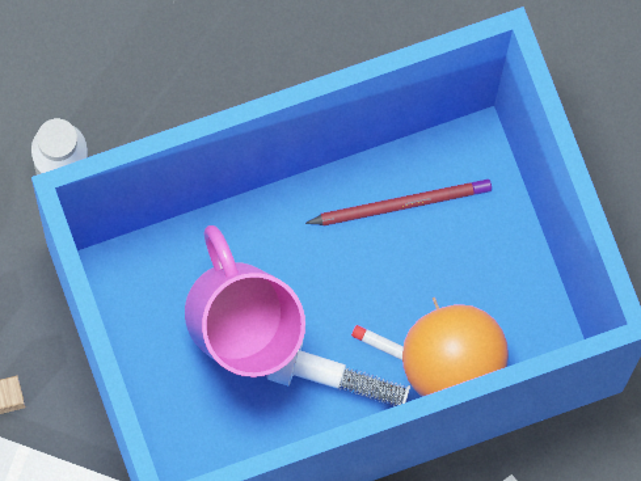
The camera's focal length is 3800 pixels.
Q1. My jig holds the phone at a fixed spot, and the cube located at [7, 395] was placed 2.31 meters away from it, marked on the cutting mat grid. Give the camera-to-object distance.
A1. Measured from the camera, the cube located at [7, 395] is 2.31 meters away.

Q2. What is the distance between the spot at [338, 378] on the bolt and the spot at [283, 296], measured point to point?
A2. The segment joining the spot at [338, 378] on the bolt and the spot at [283, 296] has a length of 0.07 meters.

